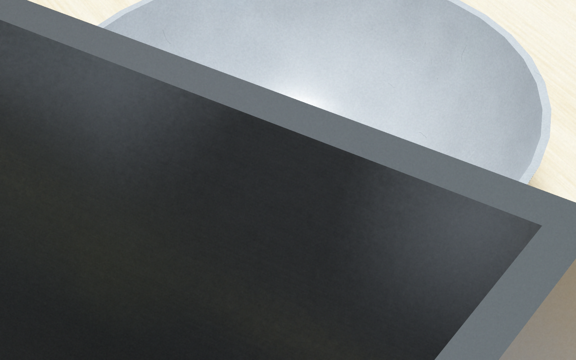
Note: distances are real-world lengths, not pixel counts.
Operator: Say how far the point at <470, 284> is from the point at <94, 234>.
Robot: approximately 4.4 in
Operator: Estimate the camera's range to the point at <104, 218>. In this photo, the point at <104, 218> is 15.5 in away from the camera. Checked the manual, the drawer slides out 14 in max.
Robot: 15.5 in
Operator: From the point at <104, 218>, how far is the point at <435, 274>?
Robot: approximately 3.8 in
